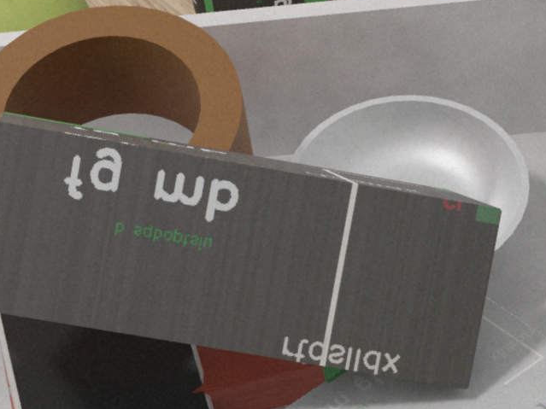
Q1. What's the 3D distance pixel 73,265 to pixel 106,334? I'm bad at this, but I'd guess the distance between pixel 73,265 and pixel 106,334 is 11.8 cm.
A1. It comes to 13.9 cm.

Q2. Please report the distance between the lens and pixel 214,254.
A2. Looks like 68.1 cm.

